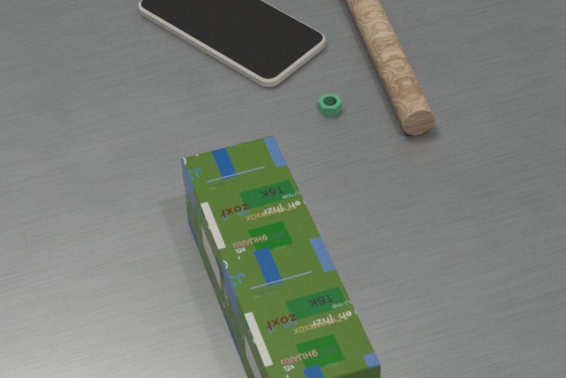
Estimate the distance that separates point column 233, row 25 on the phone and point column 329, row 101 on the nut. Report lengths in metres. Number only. 0.114
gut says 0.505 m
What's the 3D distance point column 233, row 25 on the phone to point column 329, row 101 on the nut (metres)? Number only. 0.114
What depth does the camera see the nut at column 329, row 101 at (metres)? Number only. 1.09
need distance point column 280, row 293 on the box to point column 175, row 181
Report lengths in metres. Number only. 0.192
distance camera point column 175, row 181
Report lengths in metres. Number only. 1.042
